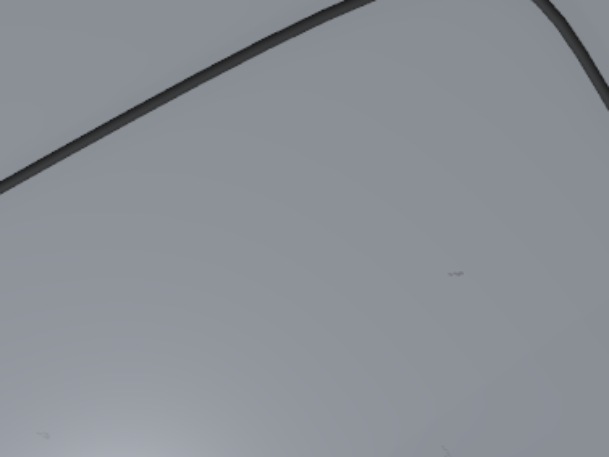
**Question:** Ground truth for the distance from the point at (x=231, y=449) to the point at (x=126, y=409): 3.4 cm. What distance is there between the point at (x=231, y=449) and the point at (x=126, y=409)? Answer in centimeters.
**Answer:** 3.4 cm

